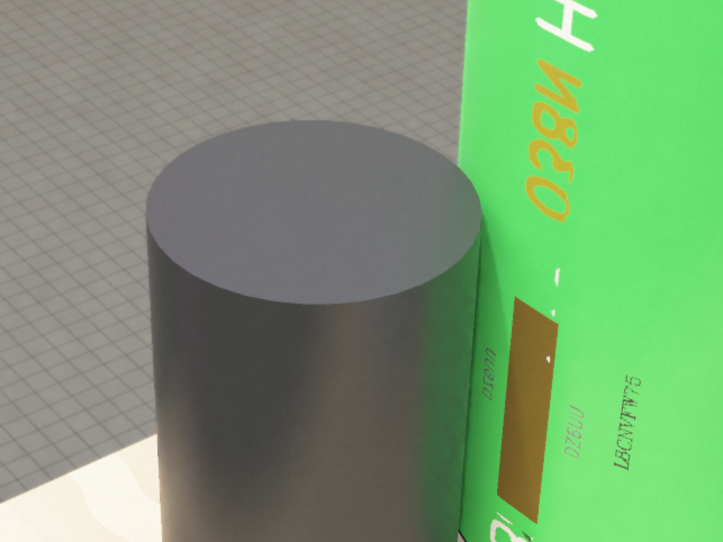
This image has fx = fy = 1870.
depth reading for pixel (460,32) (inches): 85.8
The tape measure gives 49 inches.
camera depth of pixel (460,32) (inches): 49
